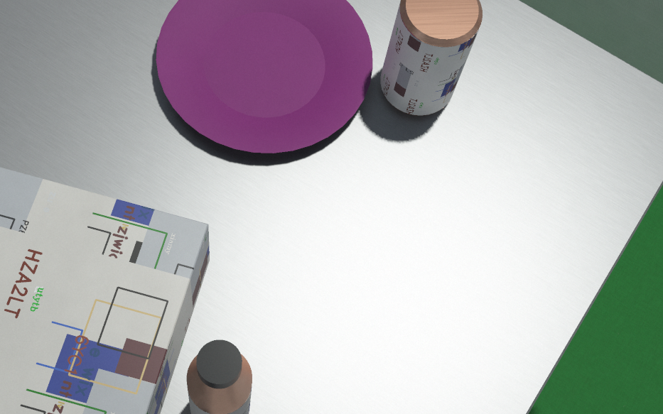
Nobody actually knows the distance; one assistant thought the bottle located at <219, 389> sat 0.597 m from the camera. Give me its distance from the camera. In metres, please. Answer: 0.707 m
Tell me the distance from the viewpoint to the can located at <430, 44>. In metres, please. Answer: 0.836 m
